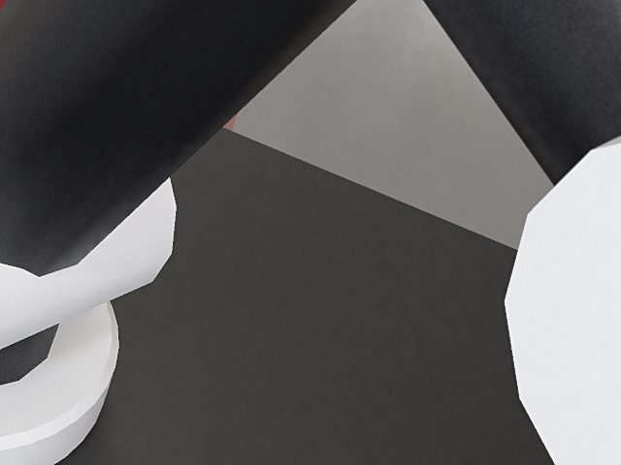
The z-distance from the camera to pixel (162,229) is 57.2 cm.
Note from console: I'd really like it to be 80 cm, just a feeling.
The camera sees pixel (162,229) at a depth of 57.2 cm.
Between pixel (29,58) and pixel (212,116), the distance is 5.9 cm.
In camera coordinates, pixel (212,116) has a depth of 43.3 cm.
